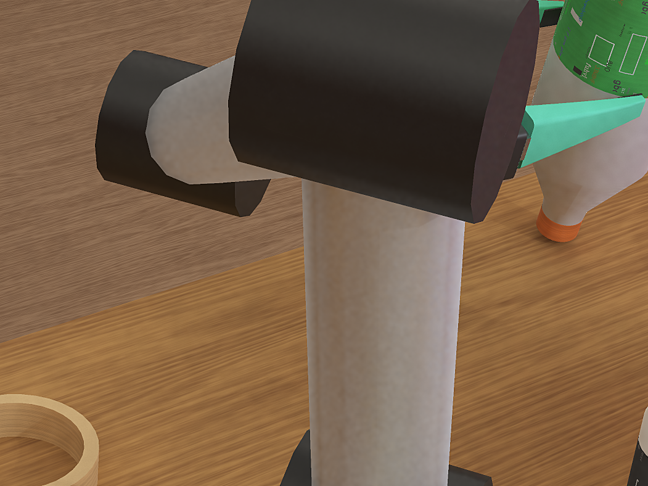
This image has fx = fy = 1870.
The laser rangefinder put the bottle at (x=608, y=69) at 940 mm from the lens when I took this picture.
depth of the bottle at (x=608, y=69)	940 mm
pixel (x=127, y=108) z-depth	847 mm
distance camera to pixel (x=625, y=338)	984 mm
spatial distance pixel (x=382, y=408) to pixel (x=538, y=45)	1988 mm
